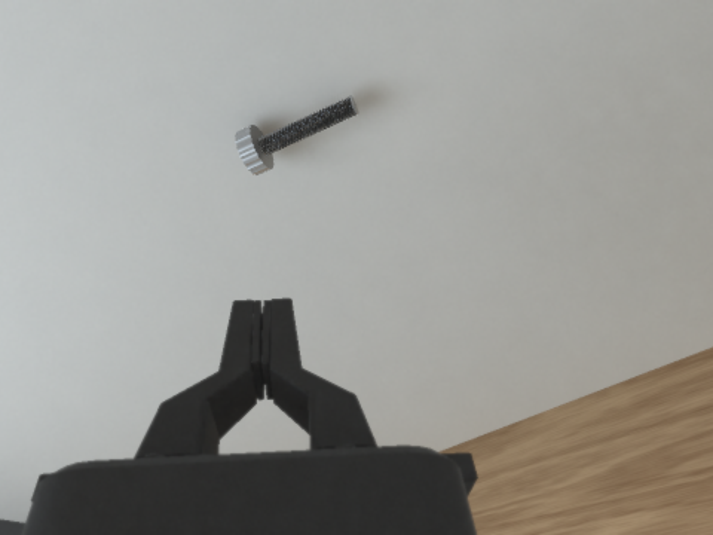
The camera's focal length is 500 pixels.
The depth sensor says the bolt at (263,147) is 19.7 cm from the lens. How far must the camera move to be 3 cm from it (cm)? 16.7
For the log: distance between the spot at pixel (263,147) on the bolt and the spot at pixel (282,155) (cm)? 1.9
